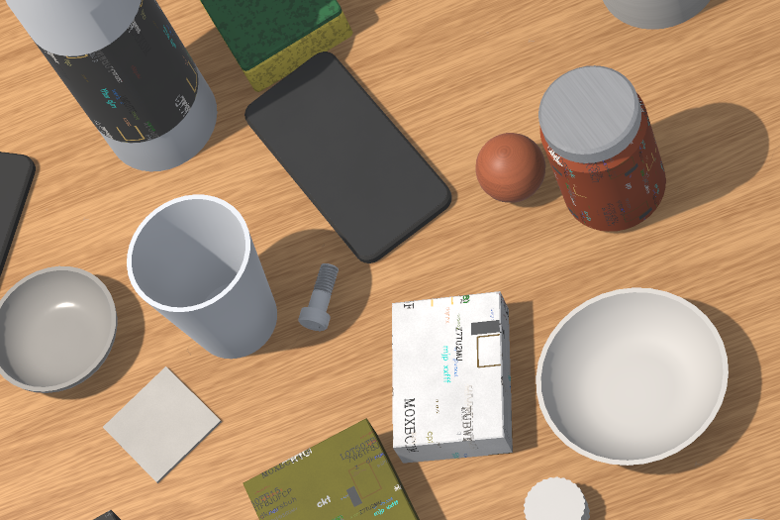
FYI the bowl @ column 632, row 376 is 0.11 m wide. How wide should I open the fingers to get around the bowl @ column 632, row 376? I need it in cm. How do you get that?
Real size = 11.0 cm (as stated)
There's nothing to calculate: the width is 11.0 cm.
